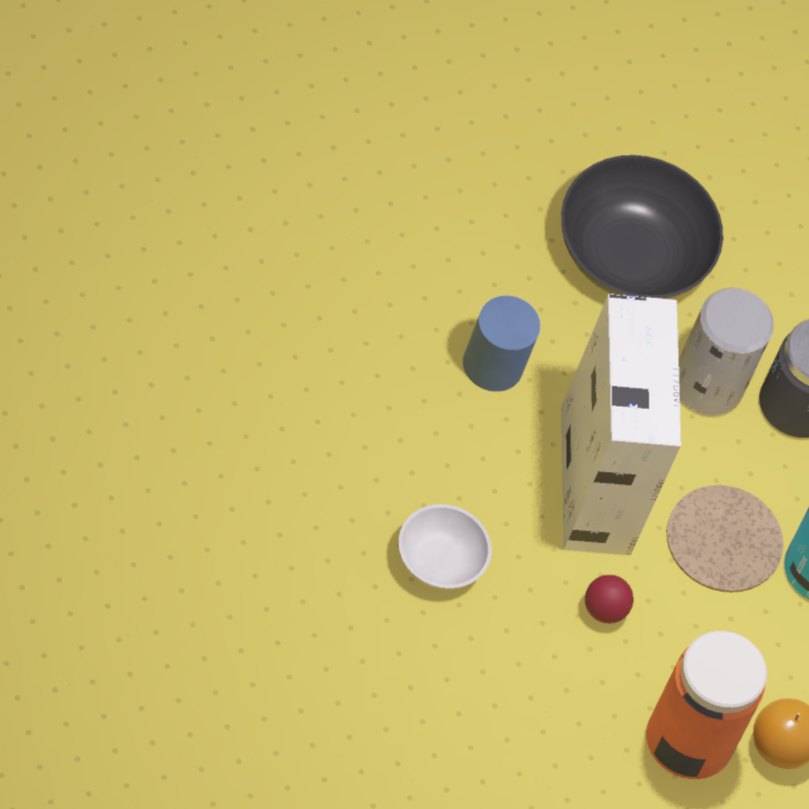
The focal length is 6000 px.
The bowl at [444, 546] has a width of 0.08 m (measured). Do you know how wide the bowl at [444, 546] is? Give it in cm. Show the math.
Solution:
Real span = 8.0 cm (from the question)
There's nothing to calculate: the width is 8.0 cm.
